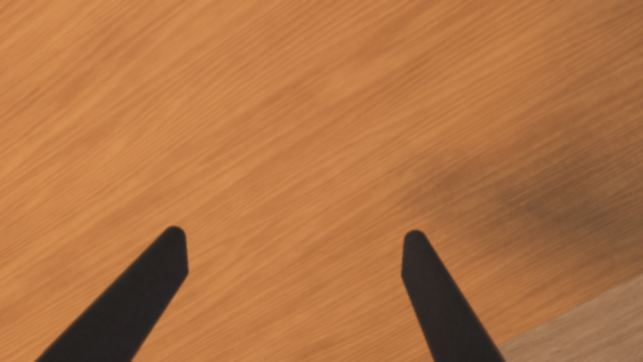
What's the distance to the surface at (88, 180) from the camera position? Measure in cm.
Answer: 35.4
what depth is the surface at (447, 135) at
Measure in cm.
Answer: 34.5
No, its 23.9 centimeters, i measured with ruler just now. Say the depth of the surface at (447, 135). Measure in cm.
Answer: 23.9
